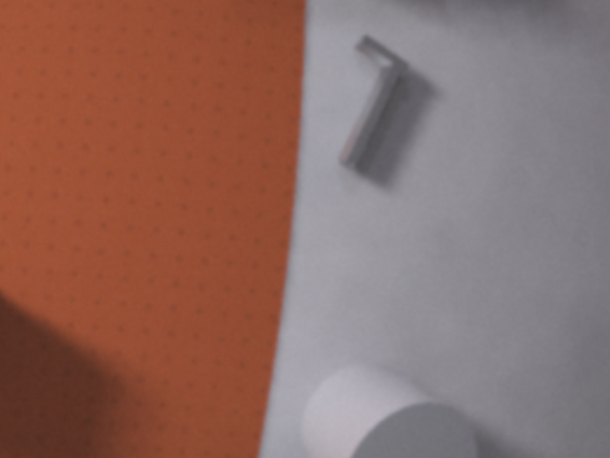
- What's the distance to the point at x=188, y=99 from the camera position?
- 18.7 centimeters.
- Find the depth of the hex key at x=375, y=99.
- 20.1 centimeters.
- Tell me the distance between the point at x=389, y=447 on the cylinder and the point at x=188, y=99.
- 13.8 centimeters.
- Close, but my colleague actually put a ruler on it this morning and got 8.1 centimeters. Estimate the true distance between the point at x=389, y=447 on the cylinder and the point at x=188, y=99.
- 8.1 centimeters.
